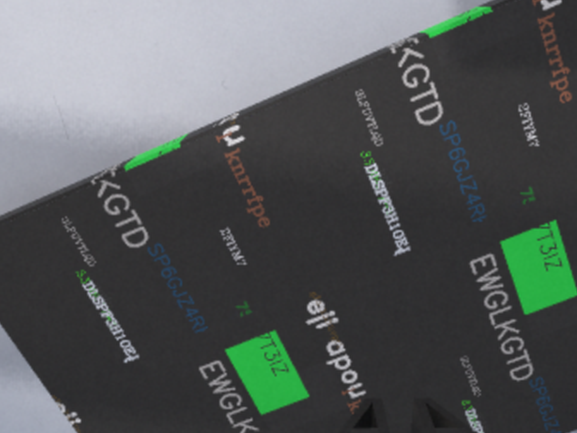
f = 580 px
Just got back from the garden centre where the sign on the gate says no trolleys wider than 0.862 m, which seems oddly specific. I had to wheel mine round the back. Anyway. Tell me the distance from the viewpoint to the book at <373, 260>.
0.154 m
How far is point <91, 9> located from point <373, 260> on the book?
0.095 m
